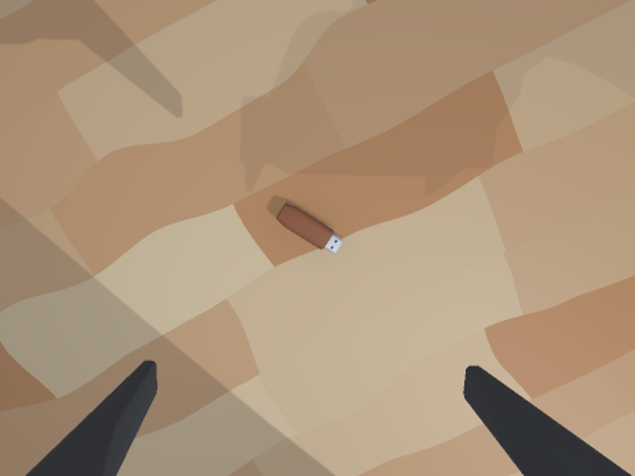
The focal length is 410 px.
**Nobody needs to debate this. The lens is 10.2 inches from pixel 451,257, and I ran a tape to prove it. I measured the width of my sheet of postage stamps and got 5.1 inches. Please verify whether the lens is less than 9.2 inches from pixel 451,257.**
no

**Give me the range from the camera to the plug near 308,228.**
Depth: 9.3 inches.

